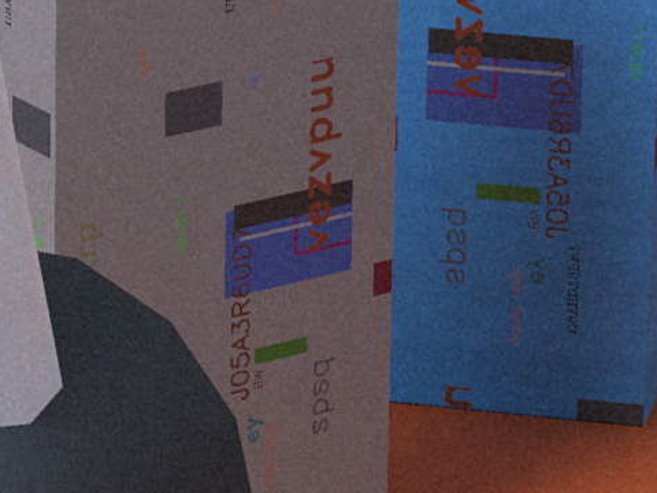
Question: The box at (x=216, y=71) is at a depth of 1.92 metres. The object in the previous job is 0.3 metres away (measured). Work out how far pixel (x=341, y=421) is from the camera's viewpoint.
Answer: 1.99 metres

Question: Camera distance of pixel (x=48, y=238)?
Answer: 1.91 metres

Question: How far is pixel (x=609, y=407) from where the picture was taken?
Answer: 2.13 metres

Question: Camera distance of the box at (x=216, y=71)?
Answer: 1.92 metres

